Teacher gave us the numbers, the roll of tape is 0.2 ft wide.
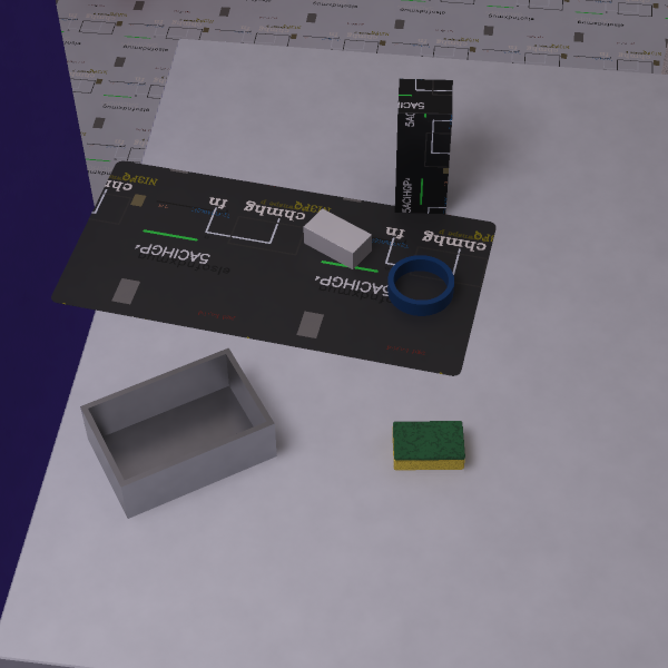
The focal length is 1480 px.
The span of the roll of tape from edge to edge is 0.2 ft.
